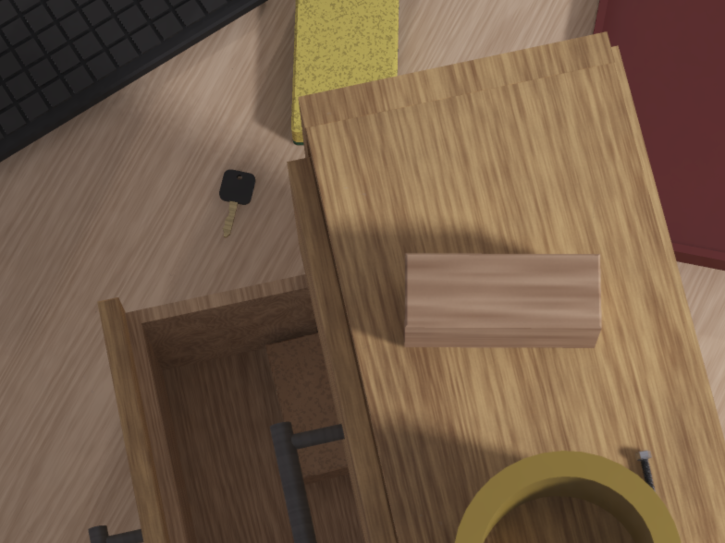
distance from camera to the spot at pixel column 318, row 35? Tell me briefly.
The spot at pixel column 318, row 35 sits 156cm from the camera.
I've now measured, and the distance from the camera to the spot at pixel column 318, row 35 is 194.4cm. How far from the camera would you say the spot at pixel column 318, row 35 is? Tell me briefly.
The spot at pixel column 318, row 35 is at a depth of 194.4cm.
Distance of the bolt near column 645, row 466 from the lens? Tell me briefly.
The z-distance from the camera to the bolt near column 645, row 466 is 122.2cm.
